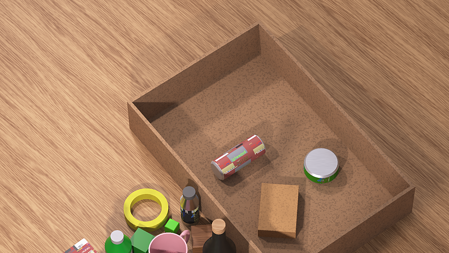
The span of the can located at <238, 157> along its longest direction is 0.14 m.
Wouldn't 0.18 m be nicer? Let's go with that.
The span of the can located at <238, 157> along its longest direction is 0.14 m.
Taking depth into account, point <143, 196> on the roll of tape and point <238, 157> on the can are 0.24 m apart.
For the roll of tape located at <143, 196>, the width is 0.11 m.
